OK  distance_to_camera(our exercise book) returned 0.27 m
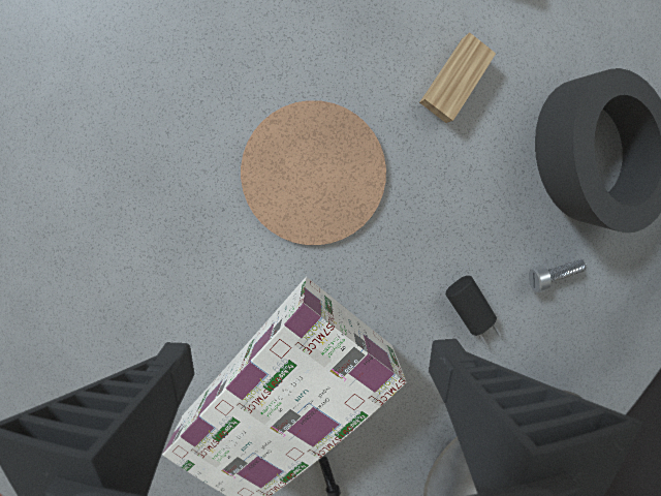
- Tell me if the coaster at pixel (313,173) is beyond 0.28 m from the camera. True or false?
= false
